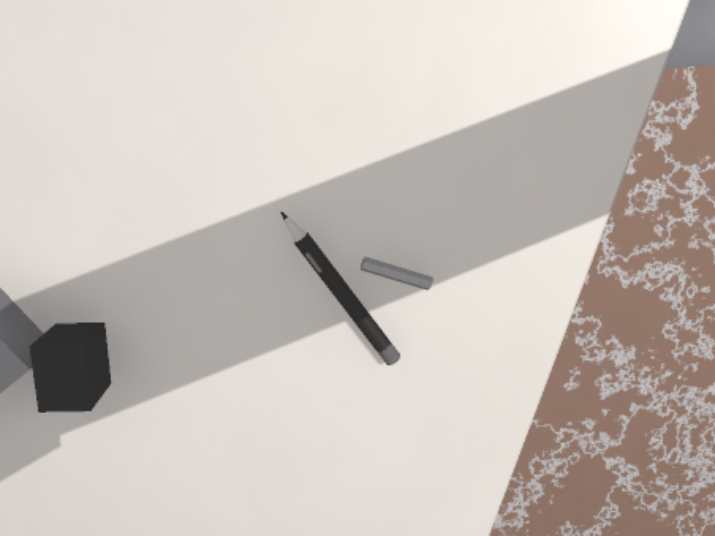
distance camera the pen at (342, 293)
approximately 16.9 inches

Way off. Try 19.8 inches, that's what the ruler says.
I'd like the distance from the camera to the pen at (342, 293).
19.8 inches

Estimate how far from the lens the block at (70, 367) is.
approximately 18.5 inches

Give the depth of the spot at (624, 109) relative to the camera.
approximately 19.4 inches

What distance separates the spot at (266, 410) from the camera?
approximately 21 inches

